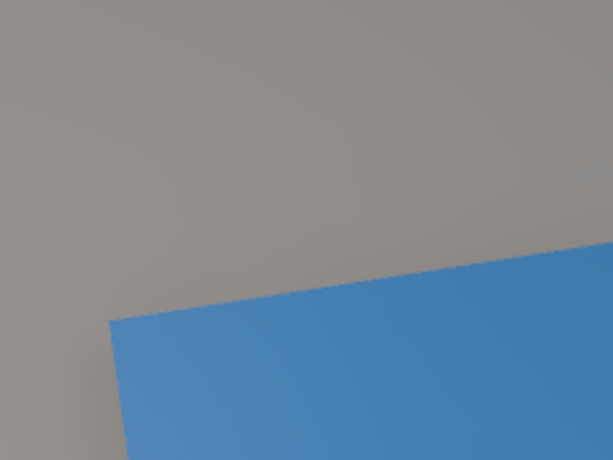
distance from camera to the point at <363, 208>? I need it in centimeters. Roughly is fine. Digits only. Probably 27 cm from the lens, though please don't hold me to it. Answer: 20
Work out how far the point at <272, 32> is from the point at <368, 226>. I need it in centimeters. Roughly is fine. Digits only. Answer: 5
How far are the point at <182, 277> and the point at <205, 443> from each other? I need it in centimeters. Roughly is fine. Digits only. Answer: 4
